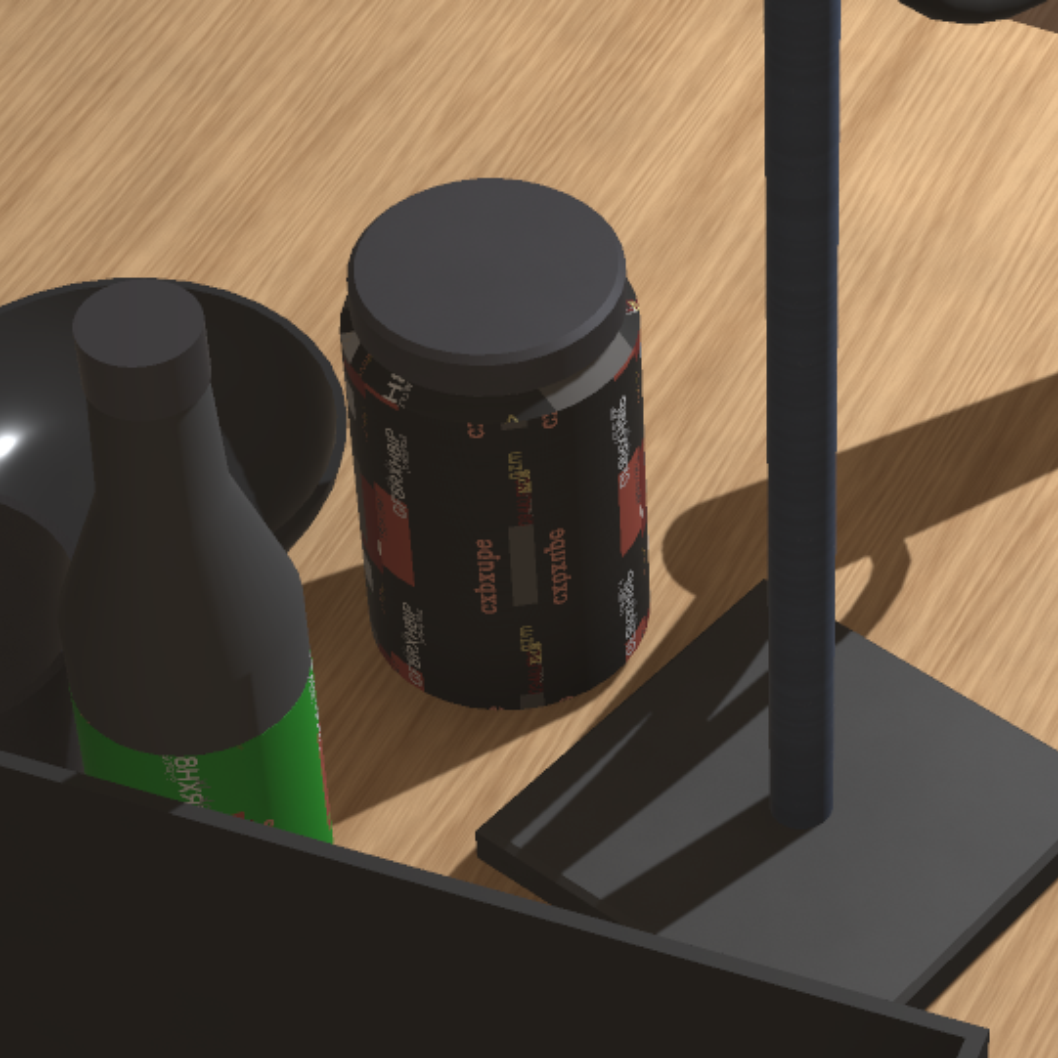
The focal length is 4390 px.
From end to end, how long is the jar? Approx. 15 cm
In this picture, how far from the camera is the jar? Approx. 116 cm
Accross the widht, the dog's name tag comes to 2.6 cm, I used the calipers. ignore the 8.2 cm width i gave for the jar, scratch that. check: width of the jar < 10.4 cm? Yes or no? Yes
